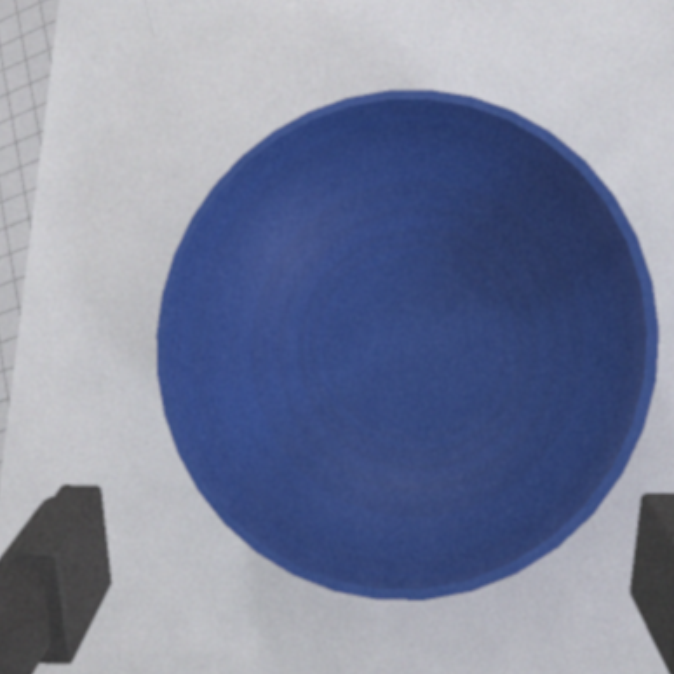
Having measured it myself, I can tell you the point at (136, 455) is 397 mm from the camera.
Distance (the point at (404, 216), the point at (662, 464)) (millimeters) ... 156
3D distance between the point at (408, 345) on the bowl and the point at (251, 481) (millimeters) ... 94
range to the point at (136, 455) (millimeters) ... 397
